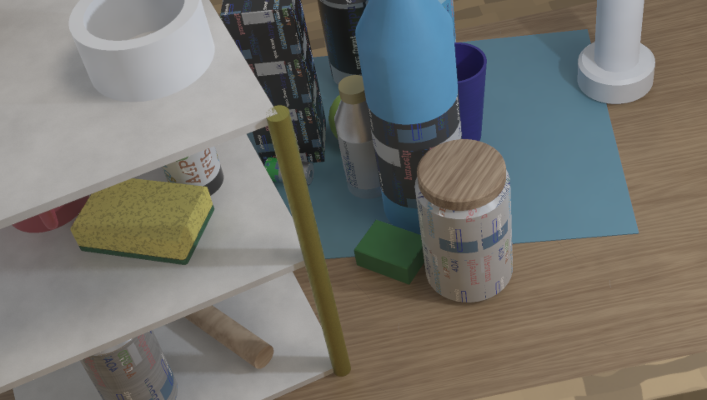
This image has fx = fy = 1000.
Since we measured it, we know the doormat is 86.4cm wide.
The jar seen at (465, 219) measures 8.2cm across.
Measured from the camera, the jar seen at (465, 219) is 87.4cm away.
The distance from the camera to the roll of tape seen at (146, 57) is 70.6cm.
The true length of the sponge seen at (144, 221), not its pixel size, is 10.7cm.
